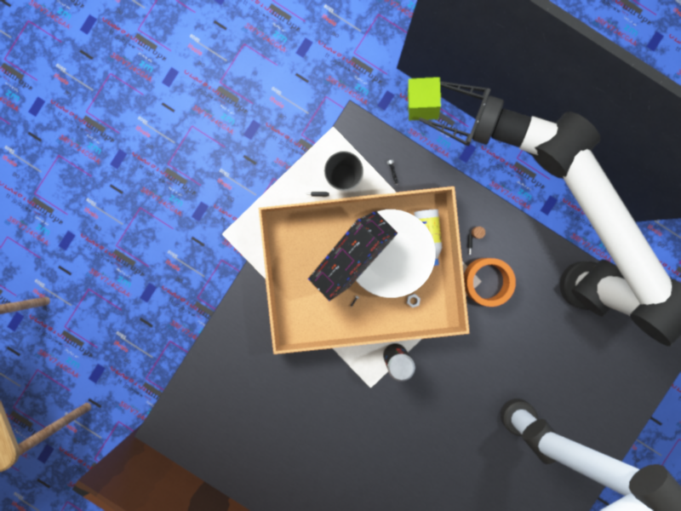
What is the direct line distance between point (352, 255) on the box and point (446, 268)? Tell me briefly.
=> 269 millimeters or so.
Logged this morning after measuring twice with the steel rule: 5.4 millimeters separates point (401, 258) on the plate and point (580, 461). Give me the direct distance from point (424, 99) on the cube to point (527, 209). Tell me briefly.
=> 1025 millimeters
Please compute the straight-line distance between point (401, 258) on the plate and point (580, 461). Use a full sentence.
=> Roughly 500 millimeters. The 5.4 millimeters figure must have the wrong number or unit.
